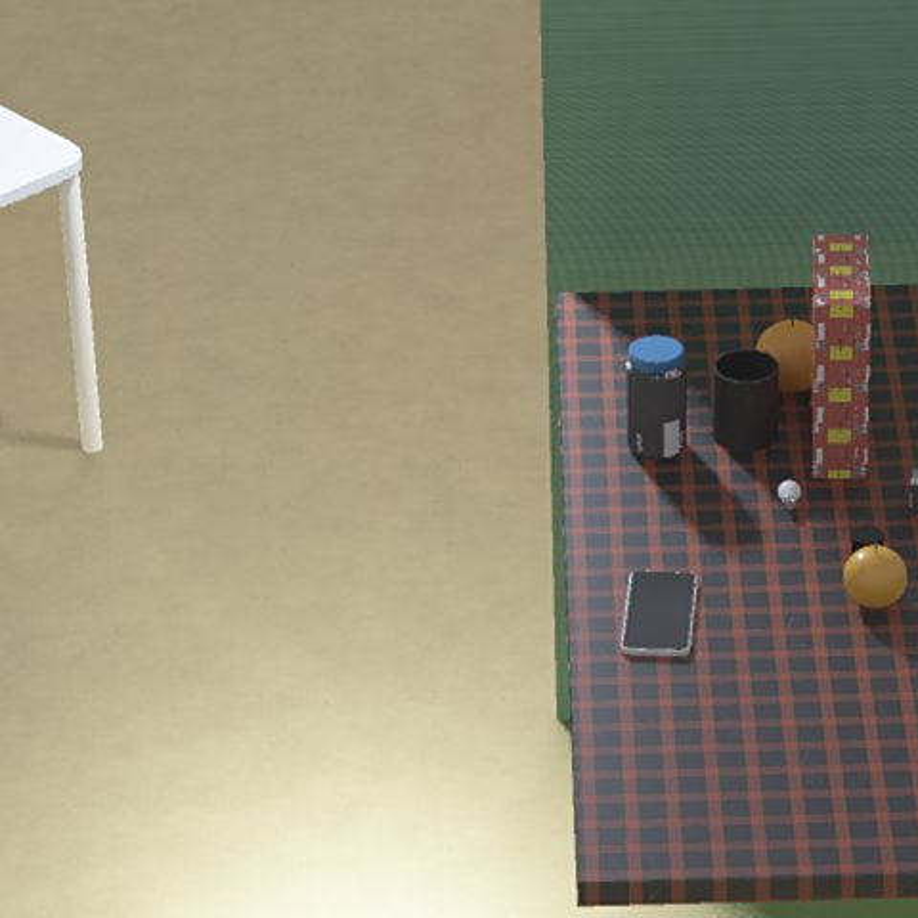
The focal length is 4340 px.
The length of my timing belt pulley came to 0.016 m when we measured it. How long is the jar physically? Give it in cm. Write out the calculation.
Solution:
Distance from the camera ~ 472.7 cm
Edge pixels: (655, 337), (655, 458)
Apparent size = 458 - 337 = 121 px
Physical size = distance from the camera * apparent size / focal length = 472.7 * 121 / 4340 = 13.2 cm
